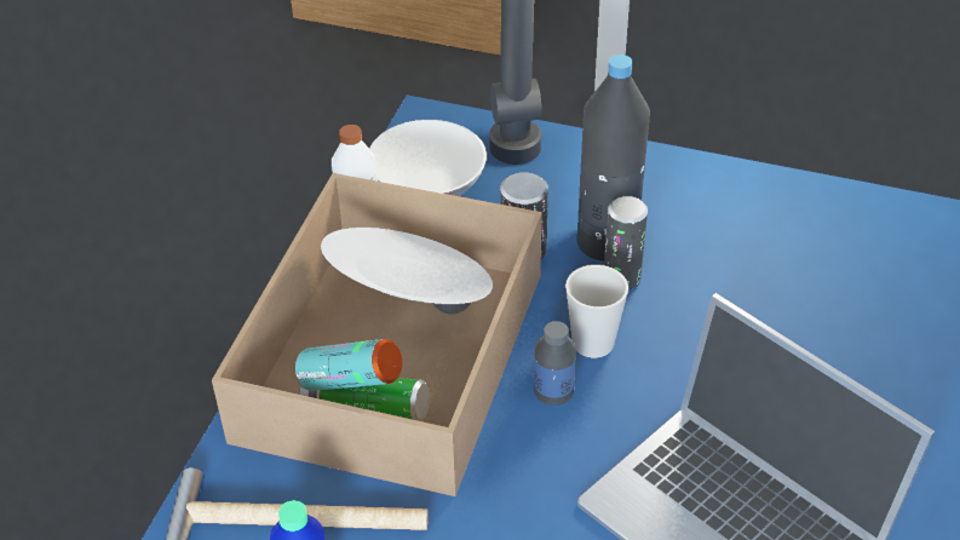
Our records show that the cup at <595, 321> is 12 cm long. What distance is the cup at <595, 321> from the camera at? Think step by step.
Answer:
True span: about 12.0 cm (as stated)
Edges: (597, 265), (597, 356)
Span in the image = 356 - 265 = 91 px
Focal length: about 1340 px
Depth = focal length * true span / span in the image = 1340 * 12.0 / 91 = 176.7 cm
